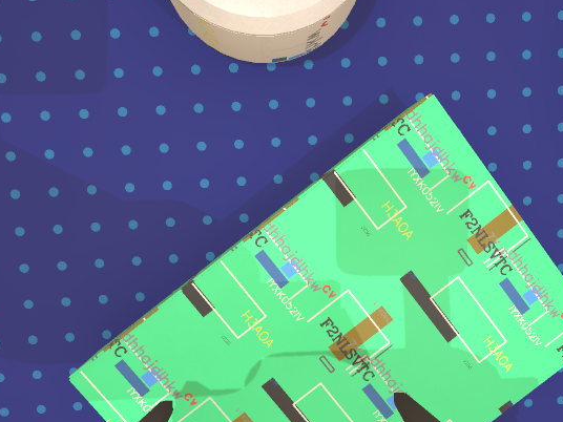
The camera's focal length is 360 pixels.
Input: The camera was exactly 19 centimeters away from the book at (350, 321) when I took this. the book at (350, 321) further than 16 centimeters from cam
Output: yes
